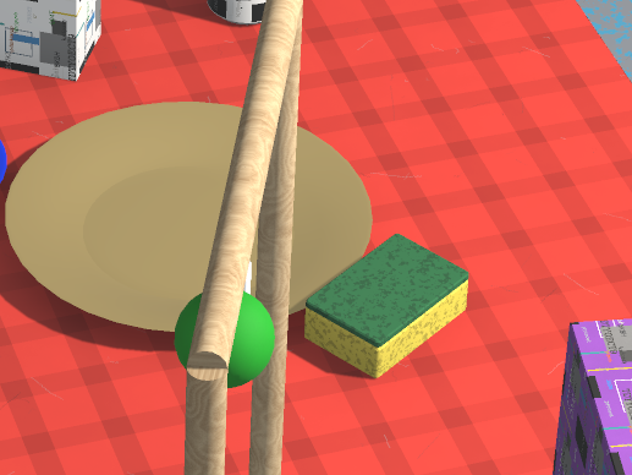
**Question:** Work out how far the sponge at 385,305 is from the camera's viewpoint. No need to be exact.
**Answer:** 2.4 m

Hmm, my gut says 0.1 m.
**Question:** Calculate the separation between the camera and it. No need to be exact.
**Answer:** 2.4 m

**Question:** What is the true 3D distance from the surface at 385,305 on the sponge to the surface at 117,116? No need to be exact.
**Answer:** 0.3 m

